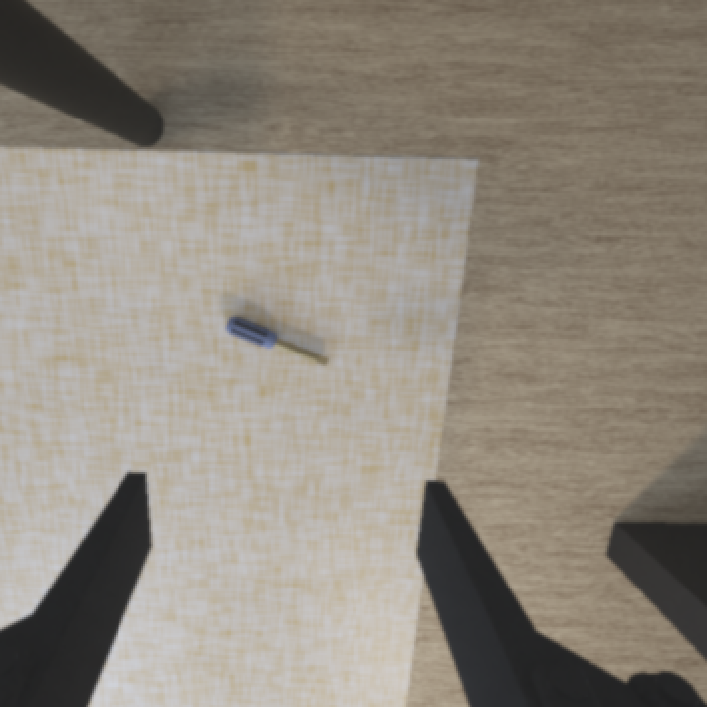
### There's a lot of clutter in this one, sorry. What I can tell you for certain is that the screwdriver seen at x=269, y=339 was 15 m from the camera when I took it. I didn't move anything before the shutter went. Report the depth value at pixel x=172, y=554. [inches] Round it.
18 inches.

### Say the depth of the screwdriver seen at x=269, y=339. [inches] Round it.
It looks closer to 15 inches, so I'd double-check that 15 m.

